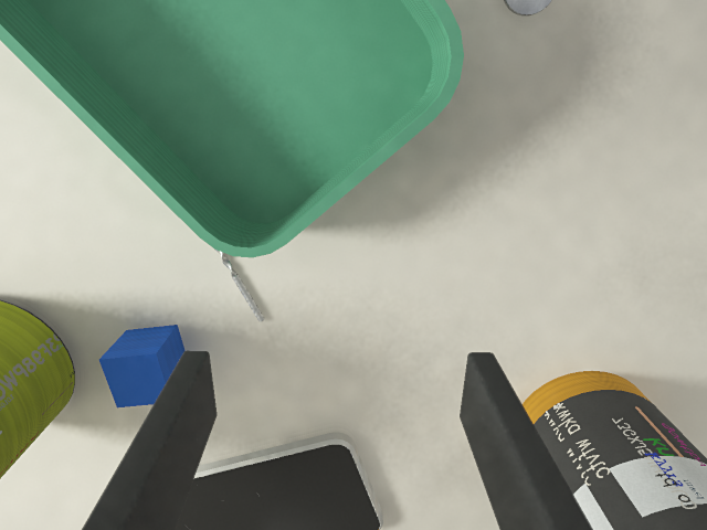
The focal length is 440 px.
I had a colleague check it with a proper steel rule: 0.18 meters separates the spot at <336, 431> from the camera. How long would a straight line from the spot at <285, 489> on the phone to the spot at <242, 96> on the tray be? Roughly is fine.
Approx. 0.15 meters.
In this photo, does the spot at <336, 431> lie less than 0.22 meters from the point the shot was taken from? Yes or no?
Yes.
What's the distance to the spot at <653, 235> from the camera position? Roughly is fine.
Approx. 0.15 meters.
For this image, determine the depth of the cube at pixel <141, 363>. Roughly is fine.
Approx. 0.14 meters.
